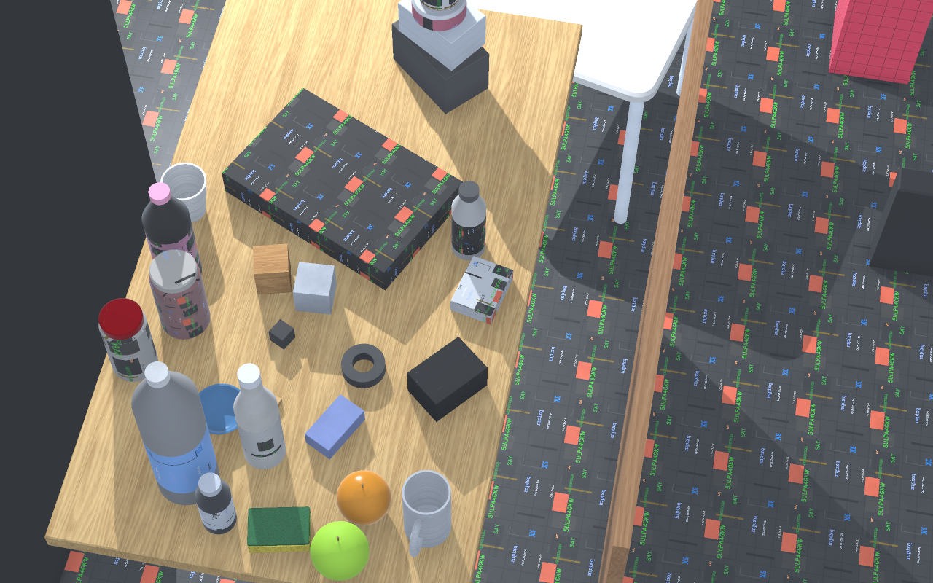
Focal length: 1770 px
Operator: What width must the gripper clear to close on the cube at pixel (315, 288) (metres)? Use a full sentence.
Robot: The width across the cube at pixel (315, 288) works out to 0.06m.
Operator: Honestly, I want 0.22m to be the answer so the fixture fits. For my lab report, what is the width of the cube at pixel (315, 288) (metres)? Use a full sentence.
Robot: The physical width of the cube at pixel (315, 288) comes out to 0.06m.
